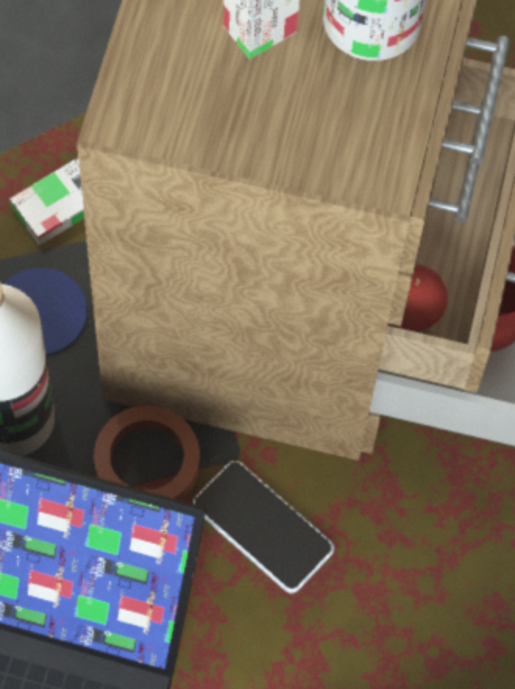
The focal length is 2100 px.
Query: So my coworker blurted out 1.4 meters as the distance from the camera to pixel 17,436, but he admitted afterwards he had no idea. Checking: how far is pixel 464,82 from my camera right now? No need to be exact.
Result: approximately 2 meters
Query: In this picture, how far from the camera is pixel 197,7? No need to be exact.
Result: approximately 1.7 meters
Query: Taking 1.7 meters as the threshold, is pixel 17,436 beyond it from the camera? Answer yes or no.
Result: yes
